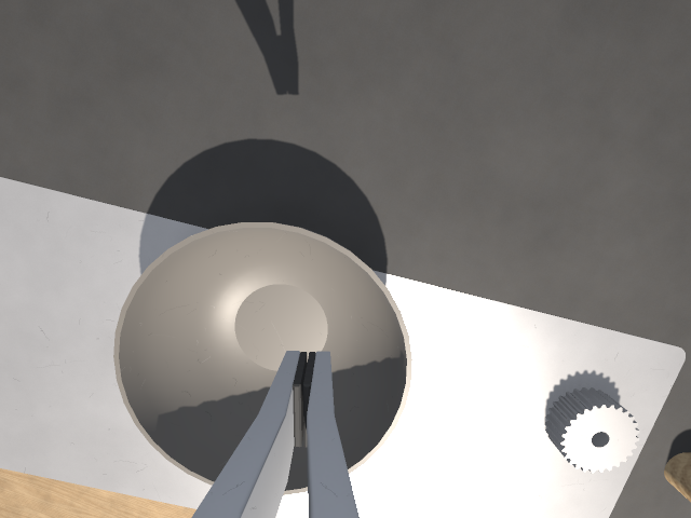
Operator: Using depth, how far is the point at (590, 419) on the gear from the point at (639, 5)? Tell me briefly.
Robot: 283 mm or so.
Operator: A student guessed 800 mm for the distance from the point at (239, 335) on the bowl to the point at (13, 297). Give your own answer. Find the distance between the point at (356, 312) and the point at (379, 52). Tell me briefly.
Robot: Around 176 mm, point to point.
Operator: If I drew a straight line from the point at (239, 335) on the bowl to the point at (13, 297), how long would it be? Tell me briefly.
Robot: Close to 171 mm.
